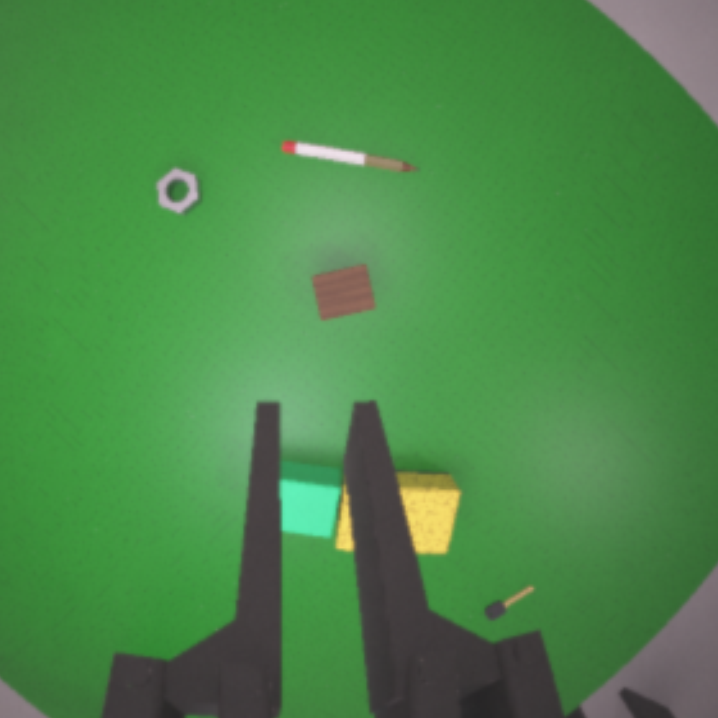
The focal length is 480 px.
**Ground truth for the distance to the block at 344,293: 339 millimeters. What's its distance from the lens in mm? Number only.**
339

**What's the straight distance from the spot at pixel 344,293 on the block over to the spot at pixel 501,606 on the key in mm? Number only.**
342

